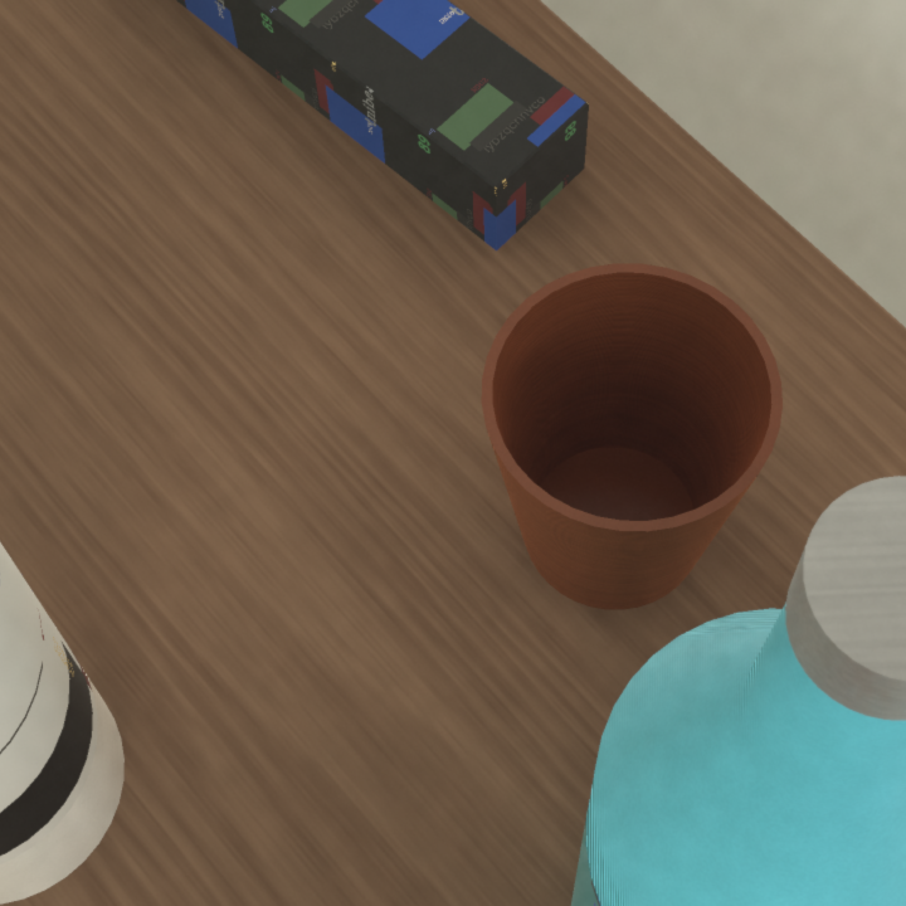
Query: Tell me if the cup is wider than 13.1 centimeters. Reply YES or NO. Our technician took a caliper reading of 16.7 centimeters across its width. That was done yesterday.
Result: YES.
